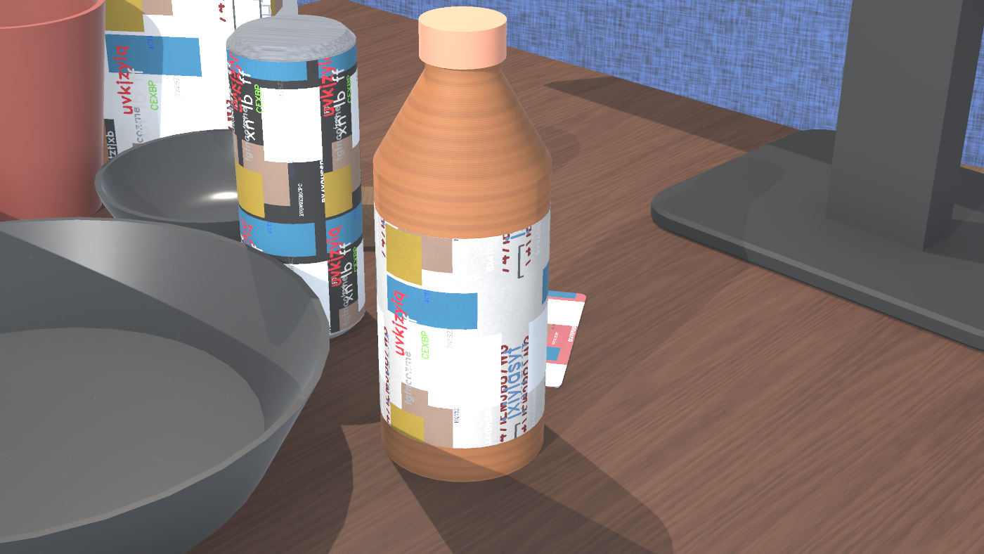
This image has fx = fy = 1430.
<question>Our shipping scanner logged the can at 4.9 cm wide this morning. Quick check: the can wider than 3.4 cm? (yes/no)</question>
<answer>yes</answer>
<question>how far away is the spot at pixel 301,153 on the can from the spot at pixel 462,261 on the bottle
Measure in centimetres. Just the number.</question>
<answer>11.6</answer>
